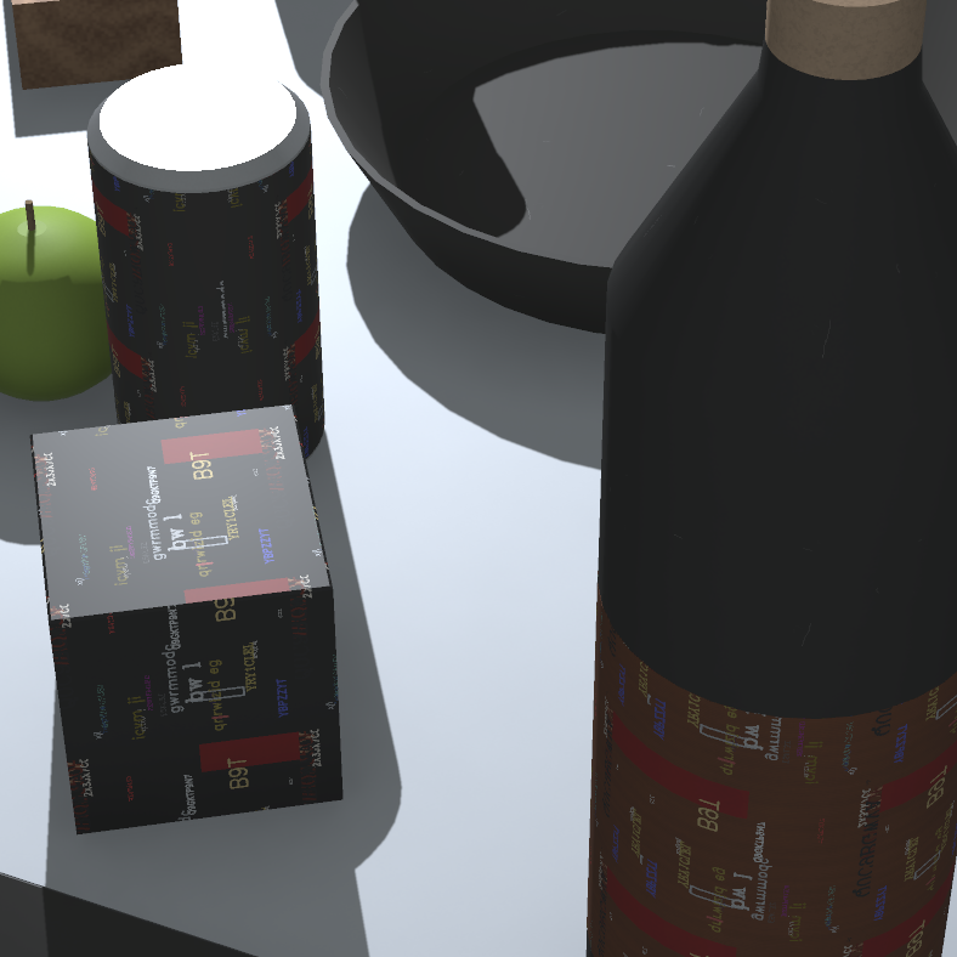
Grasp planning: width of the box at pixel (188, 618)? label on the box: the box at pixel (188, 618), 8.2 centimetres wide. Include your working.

Actual span = 8.2 cm (from the question)
So the width is 8.2 cm.
